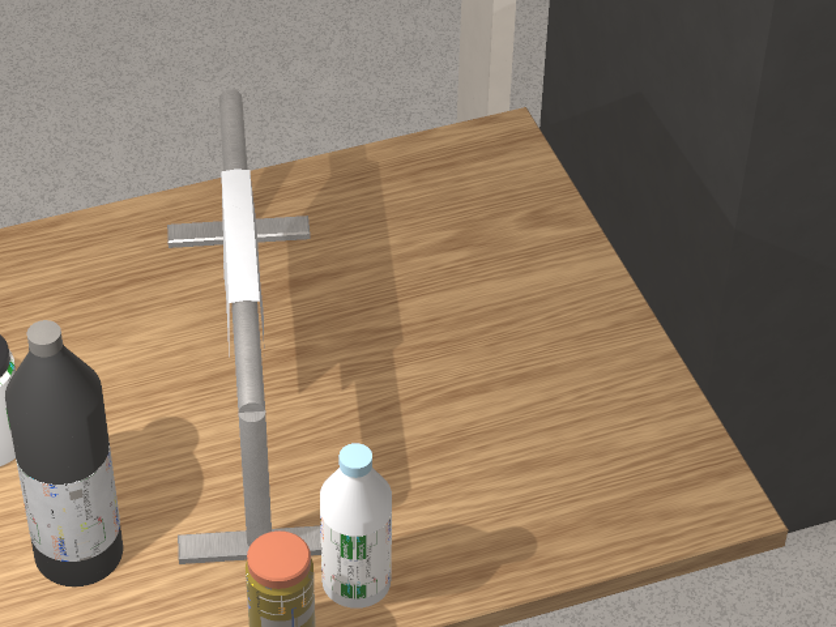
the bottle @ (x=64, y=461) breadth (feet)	0.3
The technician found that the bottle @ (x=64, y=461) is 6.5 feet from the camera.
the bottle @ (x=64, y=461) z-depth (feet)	6.5
